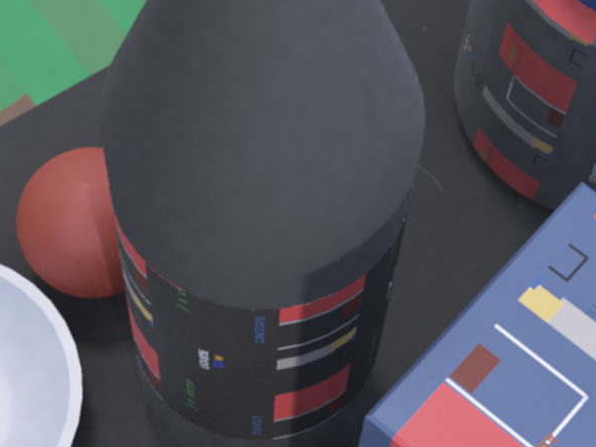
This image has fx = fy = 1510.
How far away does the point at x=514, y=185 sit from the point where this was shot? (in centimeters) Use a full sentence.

The distance from the camera to the point at x=514, y=185 is 42.2 cm.

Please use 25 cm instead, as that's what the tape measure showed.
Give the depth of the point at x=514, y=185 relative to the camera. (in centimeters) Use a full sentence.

The range from the camera to the point at x=514, y=185 is 25 cm.

